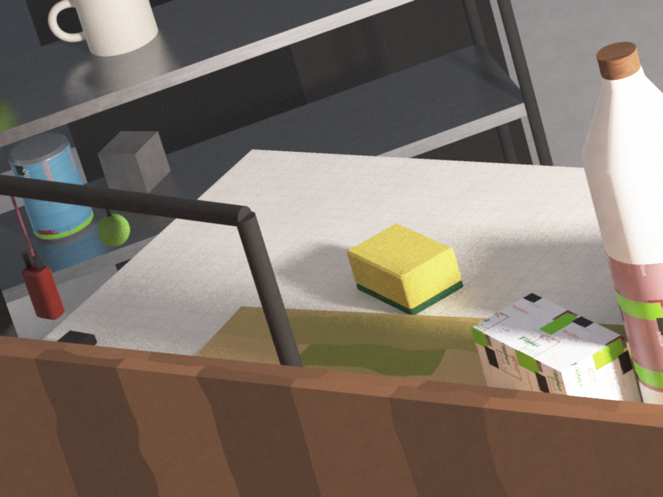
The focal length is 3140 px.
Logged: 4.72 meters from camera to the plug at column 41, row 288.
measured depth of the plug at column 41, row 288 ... 4.72 meters.
